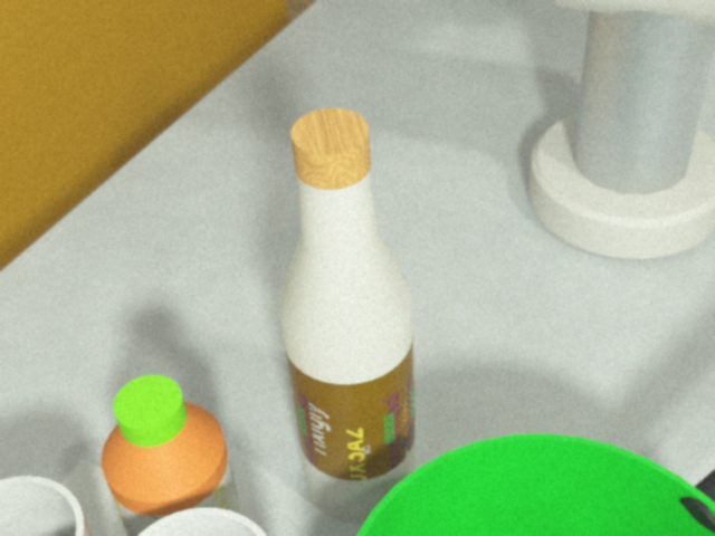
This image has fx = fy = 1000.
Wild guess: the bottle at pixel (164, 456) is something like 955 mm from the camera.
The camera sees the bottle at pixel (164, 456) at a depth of 440 mm.
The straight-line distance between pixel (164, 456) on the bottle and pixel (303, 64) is 478 mm.
